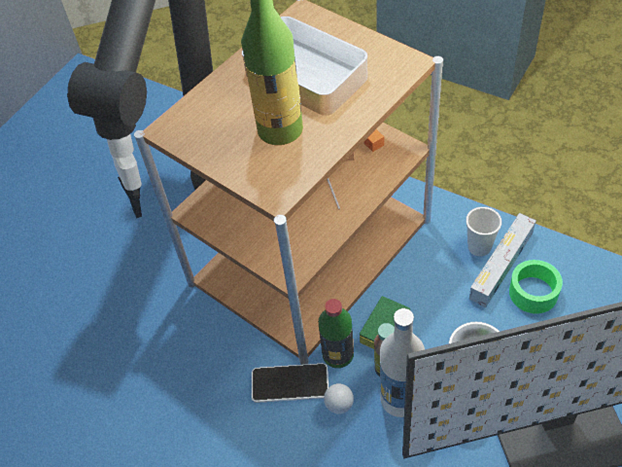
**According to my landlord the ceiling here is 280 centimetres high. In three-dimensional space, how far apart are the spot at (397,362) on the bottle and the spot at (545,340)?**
About 29 centimetres apart.

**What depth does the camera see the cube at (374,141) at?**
Around 155.9 centimetres.

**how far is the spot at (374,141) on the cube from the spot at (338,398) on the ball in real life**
Estimated: 49 centimetres.

